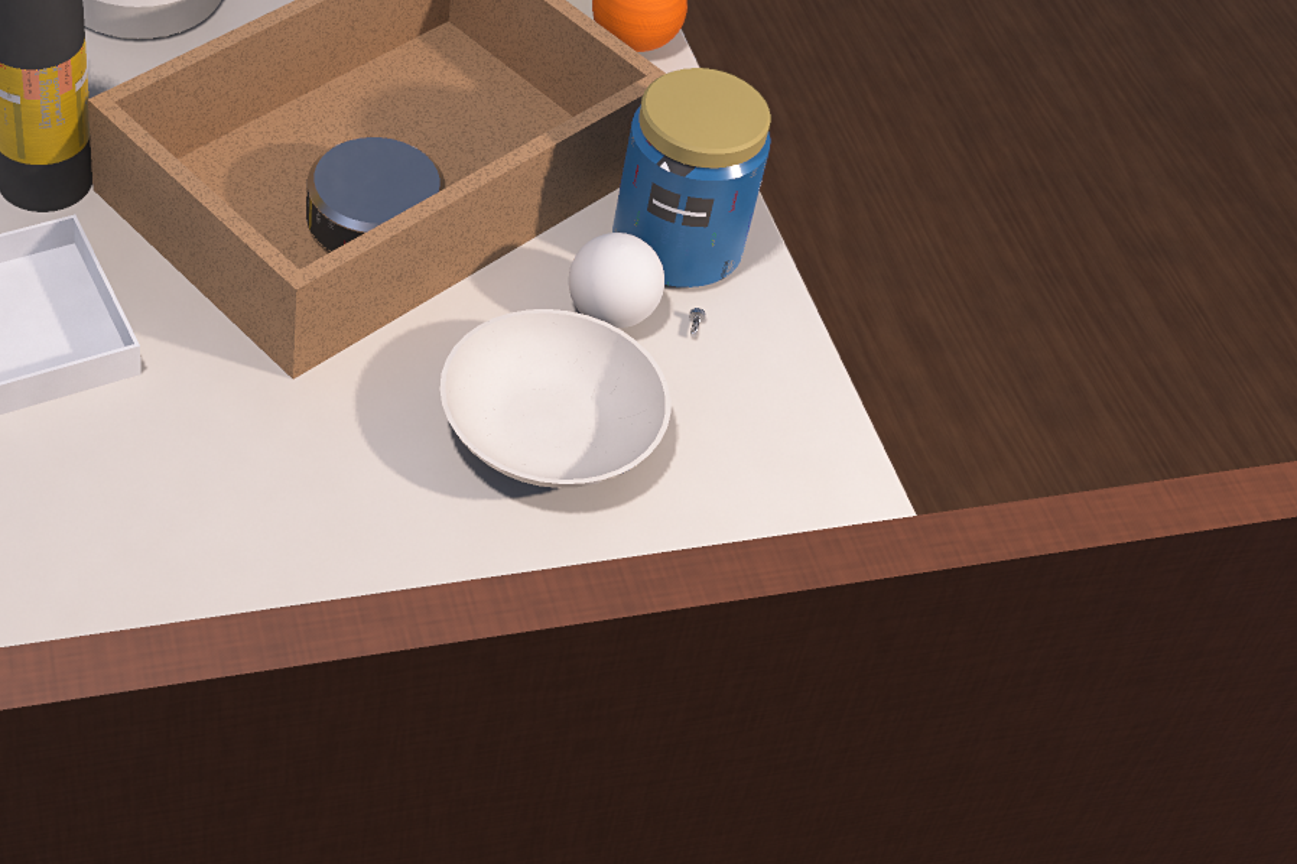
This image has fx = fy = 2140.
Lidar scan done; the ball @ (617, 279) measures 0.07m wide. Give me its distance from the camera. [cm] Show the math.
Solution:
Physical span = 7.0 cm (given)
Endpoints: (574, 261), (661, 296)
Apparent span = sqrt((661 - 574)**2 + (296 - 261)**2) = 94 px
Depth = focal length * physical span / apparent span = 2140 * 7.0 / 94 = 159.4 cm
